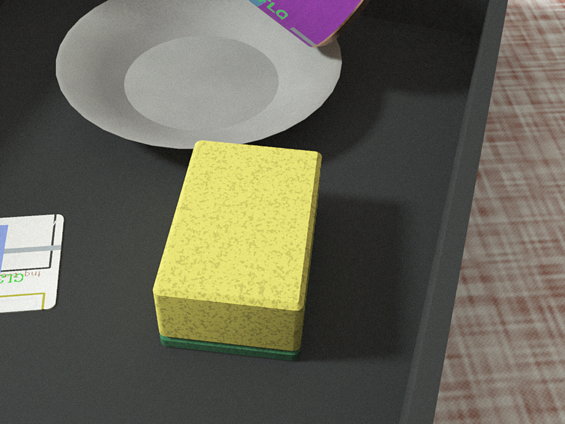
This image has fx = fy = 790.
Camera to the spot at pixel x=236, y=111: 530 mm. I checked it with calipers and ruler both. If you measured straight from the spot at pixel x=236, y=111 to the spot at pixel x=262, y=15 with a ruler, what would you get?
99 mm
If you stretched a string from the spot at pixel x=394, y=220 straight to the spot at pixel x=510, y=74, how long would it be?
182 mm
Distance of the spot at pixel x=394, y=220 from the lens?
472 mm
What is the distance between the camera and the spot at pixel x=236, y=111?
530 mm
